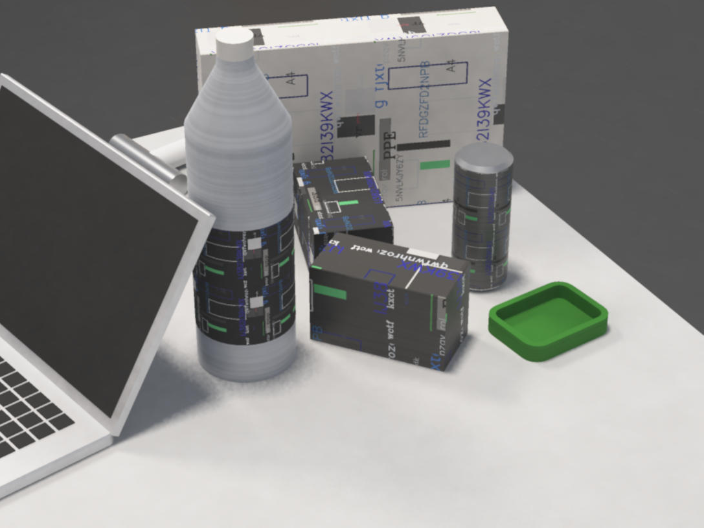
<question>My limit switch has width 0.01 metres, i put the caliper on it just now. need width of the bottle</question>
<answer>0.08 metres</answer>
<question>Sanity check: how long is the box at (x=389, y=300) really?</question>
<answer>0.14 metres</answer>
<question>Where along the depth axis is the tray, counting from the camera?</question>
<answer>1.61 metres</answer>
